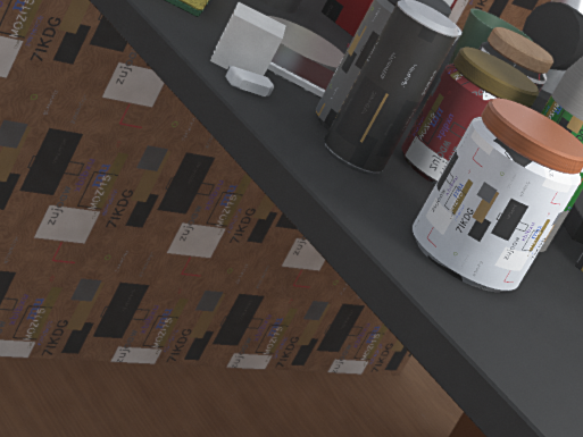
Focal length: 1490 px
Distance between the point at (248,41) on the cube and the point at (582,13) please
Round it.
Approx. 19 inches

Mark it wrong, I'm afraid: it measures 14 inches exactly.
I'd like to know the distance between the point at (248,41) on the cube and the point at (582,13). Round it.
14 inches

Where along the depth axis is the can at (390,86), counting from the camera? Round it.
Approx. 34 inches

